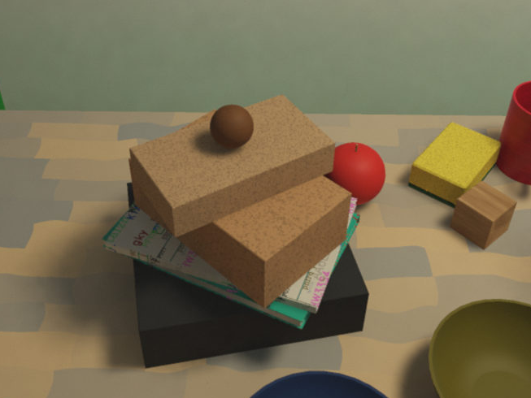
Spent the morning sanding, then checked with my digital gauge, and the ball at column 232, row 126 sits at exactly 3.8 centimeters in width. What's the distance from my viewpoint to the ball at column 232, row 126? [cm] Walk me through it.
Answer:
Real span = 3.8 cm, as given
Edges: (210, 126), (253, 126)
Span in pixels = 253 - 210 = 43 px
Focal length ≈ 680 px
Distance = focal length × real span / span in pixels = 680 × 3.8 / 43 = 60.1 cm
